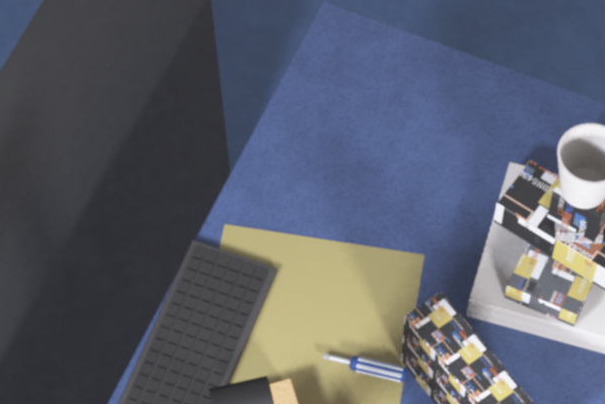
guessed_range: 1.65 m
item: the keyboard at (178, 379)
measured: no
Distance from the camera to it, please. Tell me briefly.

The depth at the keyboard at (178, 379) is 2.5 m.

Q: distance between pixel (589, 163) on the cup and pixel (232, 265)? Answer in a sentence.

As the crow flies, pixel (589, 163) on the cup to pixel (232, 265) is 0.53 m.

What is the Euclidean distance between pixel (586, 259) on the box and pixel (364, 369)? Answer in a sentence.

The segment joining pixel (586, 259) on the box and pixel (364, 369) has a length of 0.34 m.

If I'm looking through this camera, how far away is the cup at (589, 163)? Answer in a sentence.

The distance between the lens and the cup at (589, 163) is 2.37 m.

